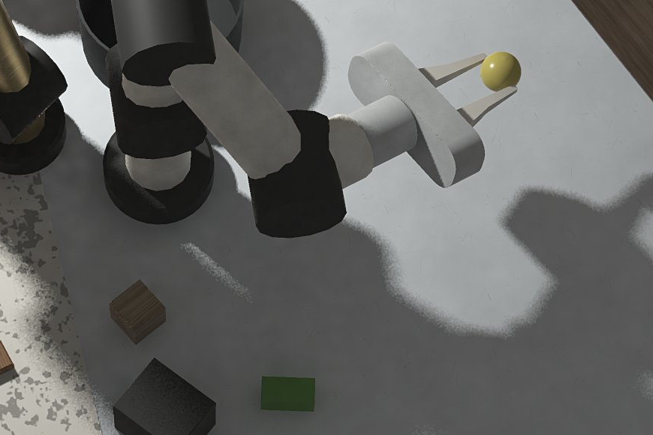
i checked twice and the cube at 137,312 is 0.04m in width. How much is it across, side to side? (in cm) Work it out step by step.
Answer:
Actual size: about 4.0 cm (as stated)
No estimate is needed, so the answer is 4.0 cm.
